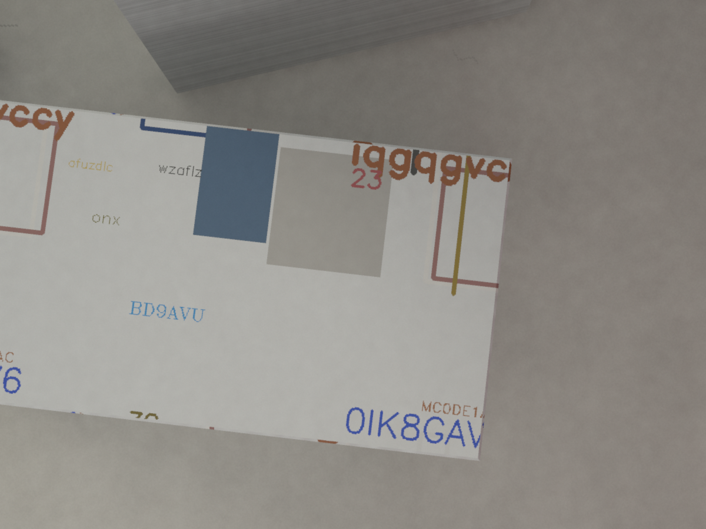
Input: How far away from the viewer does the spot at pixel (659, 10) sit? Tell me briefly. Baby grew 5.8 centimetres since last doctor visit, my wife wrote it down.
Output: About 46.6 centimetres.
